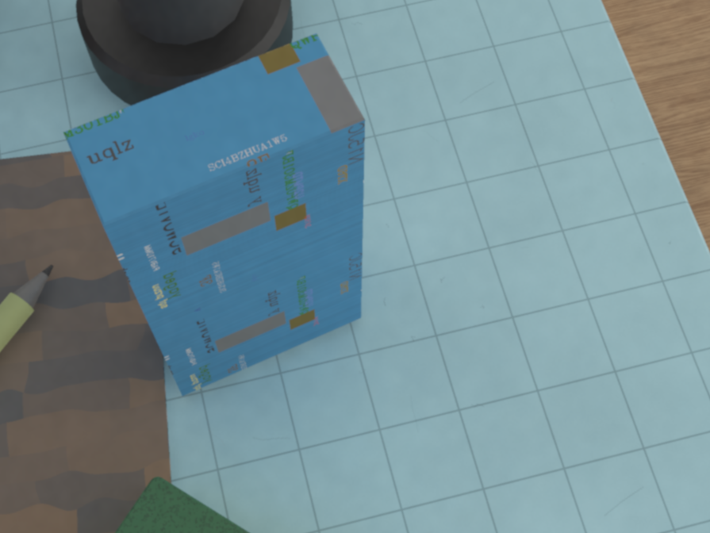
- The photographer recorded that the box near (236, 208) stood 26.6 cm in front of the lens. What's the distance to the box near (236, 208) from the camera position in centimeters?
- 26.6 cm.
